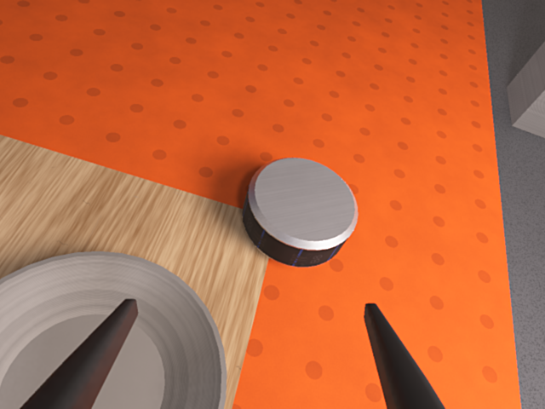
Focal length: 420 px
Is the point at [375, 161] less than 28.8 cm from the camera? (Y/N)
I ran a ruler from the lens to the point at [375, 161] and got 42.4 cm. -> N.
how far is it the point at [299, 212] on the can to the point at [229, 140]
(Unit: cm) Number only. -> 12.2
